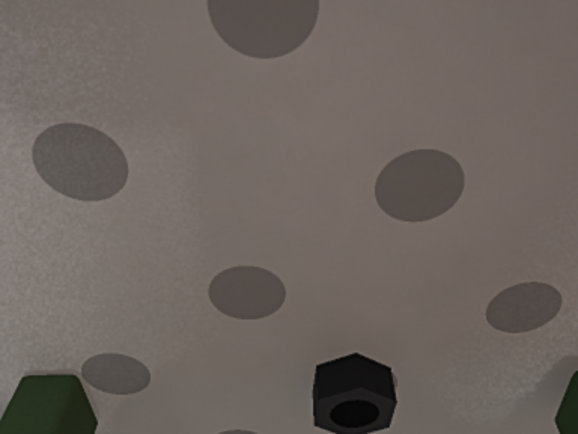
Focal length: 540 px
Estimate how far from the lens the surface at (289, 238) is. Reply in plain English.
The distance from the camera to the surface at (289, 238) is 9.5 cm.
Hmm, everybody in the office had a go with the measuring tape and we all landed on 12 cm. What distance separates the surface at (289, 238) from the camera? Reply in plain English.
The surface at (289, 238) sits 12 cm from the camera.
